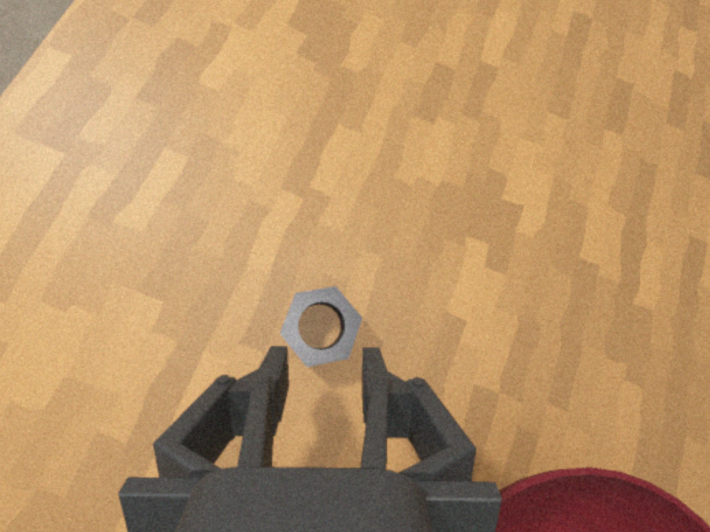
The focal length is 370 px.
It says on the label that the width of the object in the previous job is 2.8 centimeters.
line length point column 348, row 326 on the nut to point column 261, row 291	5.5 centimeters
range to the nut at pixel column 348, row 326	20.2 centimeters
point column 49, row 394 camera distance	19.1 centimeters
